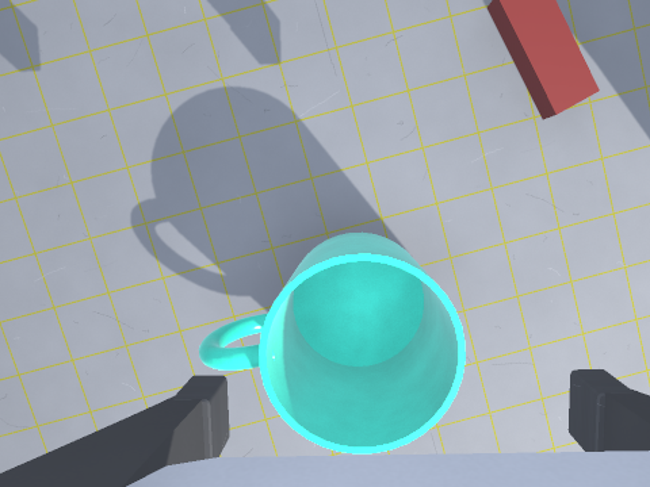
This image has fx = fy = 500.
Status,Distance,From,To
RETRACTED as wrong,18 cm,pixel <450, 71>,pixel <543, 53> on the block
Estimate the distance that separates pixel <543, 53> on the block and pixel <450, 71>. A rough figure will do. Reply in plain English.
approx 5 cm
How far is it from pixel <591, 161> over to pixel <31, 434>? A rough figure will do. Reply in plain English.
38 cm
